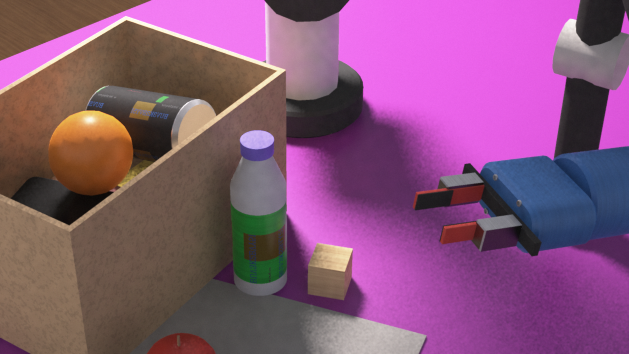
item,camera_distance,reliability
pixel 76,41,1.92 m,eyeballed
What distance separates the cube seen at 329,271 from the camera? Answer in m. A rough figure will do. About 1.06 m.
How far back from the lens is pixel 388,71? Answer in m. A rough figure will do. About 1.43 m.
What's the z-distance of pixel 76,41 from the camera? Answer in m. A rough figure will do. About 1.48 m.
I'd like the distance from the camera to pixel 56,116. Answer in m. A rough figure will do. About 1.12 m.
